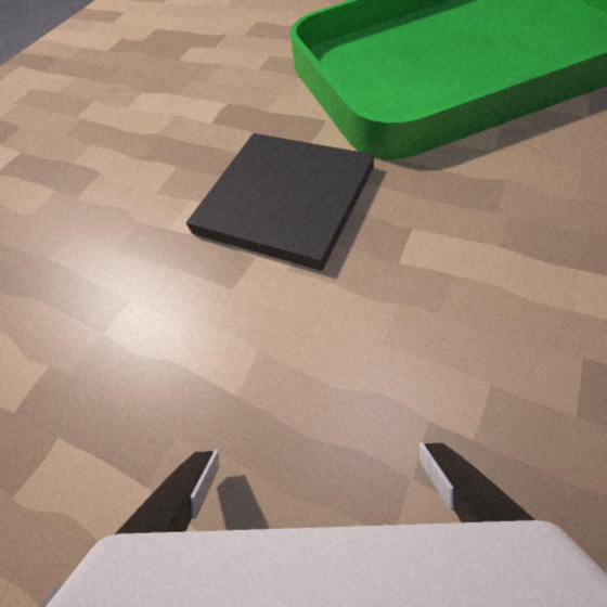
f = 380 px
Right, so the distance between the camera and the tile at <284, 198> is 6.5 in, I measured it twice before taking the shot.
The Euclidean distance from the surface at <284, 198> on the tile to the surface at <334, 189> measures 0.9 in.
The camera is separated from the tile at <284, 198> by 6.5 in.
